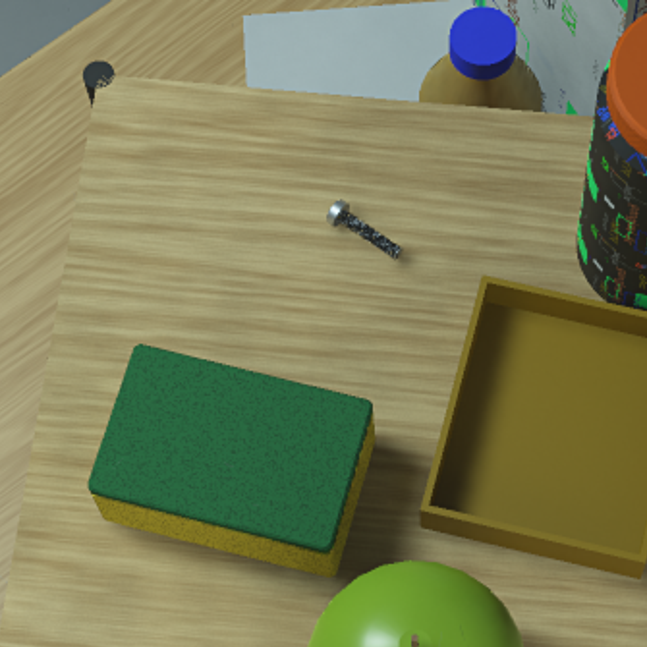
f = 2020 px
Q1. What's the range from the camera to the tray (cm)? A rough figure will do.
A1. 81 centimeters

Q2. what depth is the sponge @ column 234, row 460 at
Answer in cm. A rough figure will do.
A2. 76 centimeters

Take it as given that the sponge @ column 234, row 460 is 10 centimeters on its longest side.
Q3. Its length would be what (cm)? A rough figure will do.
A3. 10 centimeters

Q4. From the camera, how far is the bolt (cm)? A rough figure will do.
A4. 84 centimeters

